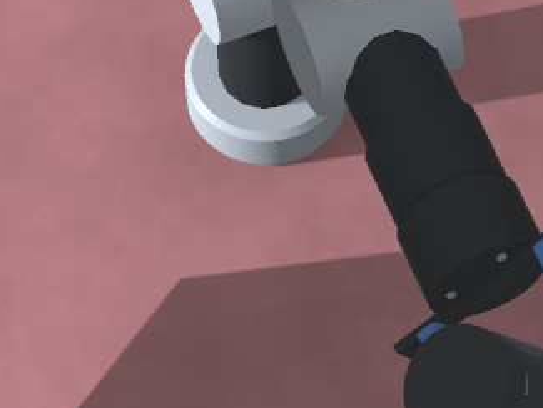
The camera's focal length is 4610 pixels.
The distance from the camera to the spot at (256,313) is 267 centimeters.
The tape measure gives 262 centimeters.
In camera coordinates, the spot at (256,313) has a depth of 262 centimeters.
